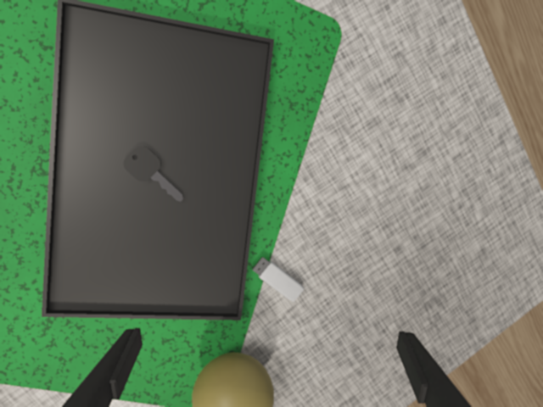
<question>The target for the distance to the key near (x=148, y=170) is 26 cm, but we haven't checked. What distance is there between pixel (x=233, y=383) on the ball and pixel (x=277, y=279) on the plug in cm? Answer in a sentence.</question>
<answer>It comes to 9 cm.</answer>
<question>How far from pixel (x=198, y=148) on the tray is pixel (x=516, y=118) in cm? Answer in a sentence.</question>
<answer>That's roughly 145.4 cm.</answer>
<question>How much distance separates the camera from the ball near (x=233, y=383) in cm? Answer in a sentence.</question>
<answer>I'd estimate 29.4 cm.</answer>
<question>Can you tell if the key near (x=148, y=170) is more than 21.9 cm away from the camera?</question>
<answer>Yes.</answer>
